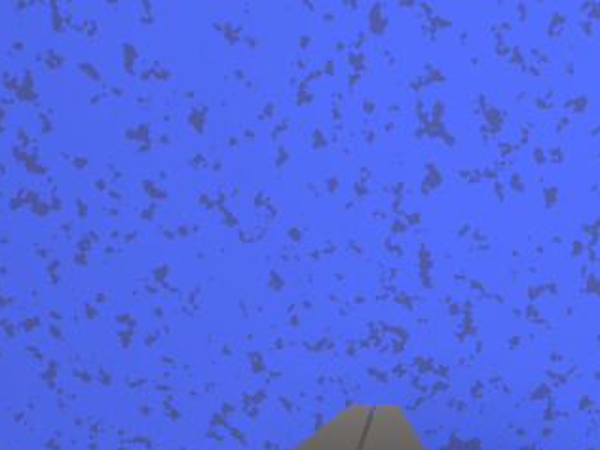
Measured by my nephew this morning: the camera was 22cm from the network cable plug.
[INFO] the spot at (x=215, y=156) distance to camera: 21cm
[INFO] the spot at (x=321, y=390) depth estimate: 22cm
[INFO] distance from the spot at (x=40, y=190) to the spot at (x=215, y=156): 6cm
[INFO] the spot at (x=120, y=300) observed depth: 23cm
